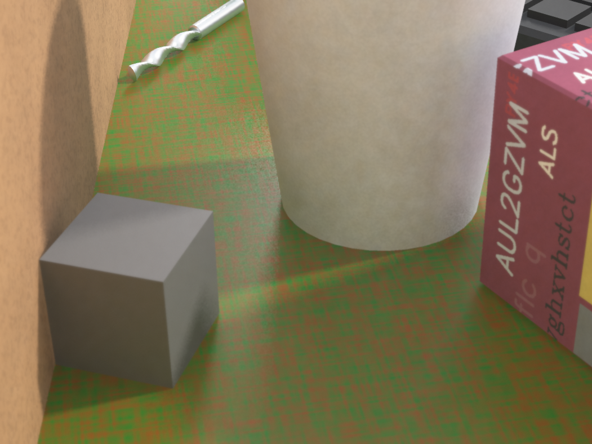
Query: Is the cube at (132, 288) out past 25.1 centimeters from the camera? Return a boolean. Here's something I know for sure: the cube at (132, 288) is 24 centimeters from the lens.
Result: False.
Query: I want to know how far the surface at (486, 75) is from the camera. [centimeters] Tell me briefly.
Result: 27.1 centimeters.
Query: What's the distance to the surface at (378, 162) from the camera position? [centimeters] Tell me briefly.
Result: 27.6 centimeters from the camera.
